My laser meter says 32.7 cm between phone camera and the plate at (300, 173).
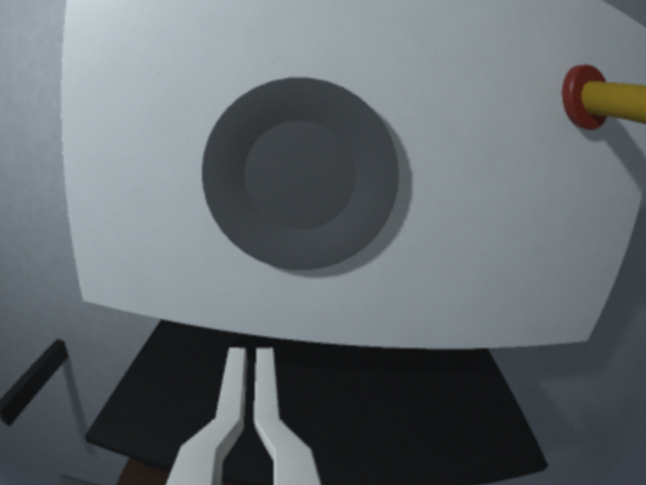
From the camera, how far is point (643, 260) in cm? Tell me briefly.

Along the camera's viewing axis, point (643, 260) is 124.2 cm out.

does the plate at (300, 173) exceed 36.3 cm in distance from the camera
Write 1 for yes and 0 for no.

0

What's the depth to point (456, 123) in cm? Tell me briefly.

Relative to the camera, point (456, 123) sits at a depth of 31.4 cm.

